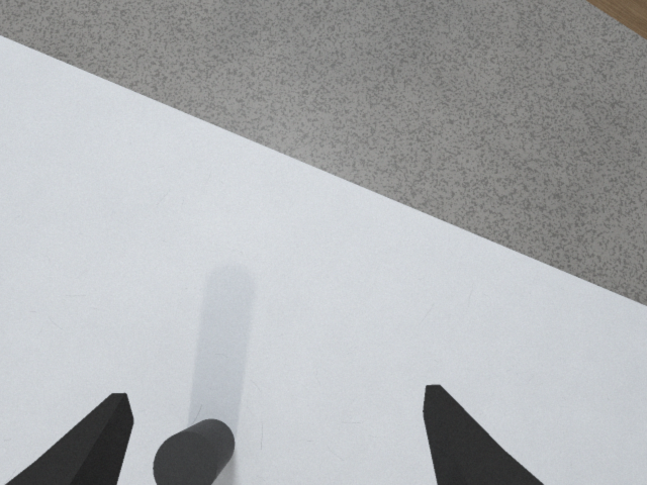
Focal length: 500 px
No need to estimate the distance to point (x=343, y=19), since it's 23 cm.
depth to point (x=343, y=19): 23 cm
